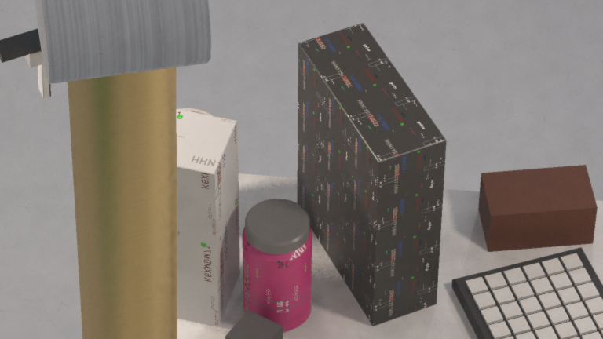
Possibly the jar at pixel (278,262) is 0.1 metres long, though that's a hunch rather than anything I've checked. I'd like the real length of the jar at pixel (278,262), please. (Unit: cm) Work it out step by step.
Distance ≈ 235.5 cm
Opposite edges: (277, 198), (277, 323)
Span in the image = 323 − 198 = 125 px
Focal length ≈ 2600 px
True span = distance × span in the image ÷ focal length = 235.5 × 125 ÷ 2600 = 11.3 cm
